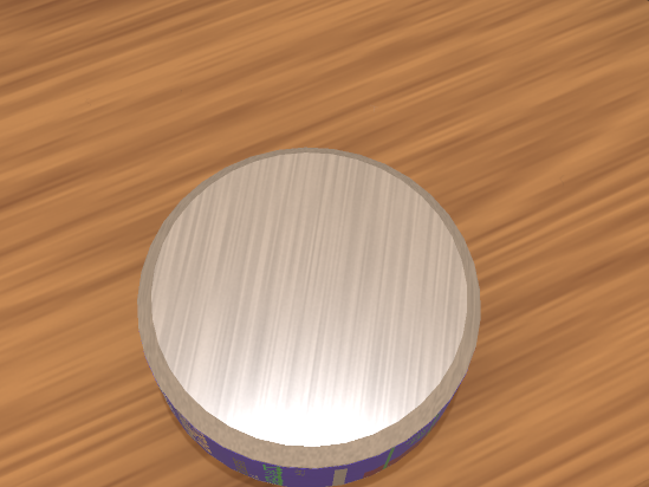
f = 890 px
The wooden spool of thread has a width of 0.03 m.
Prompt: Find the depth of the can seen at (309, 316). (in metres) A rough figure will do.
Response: Approx. 0.21 m

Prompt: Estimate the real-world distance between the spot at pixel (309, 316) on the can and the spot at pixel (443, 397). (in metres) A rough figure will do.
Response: Approx. 0.04 m

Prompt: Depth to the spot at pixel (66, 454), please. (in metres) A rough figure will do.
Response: Approx. 0.23 m

